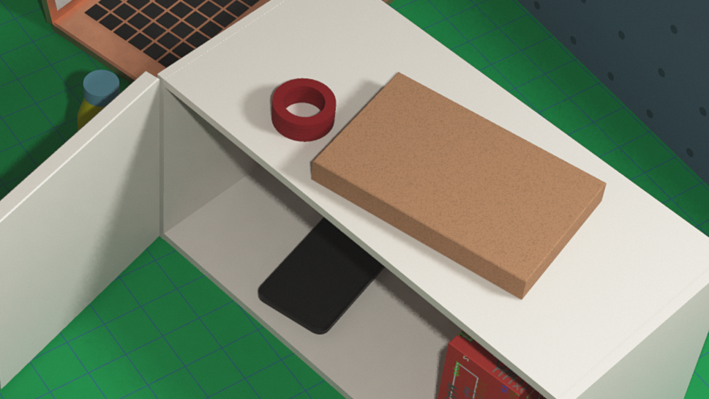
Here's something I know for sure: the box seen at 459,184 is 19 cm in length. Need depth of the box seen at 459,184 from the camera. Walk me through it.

Real span ≈ 19.0 cm (your figure)
Edge pixels: (352, 120), (567, 243)
Span in pixels = √((567 − 352)² + (243 − 120)²) = 248 px
Focal length ≈ 1910 px
Depth = focal length × real span ÷ span in pixels = 1910 × 19.0 ÷ 248 = 146.3 cm
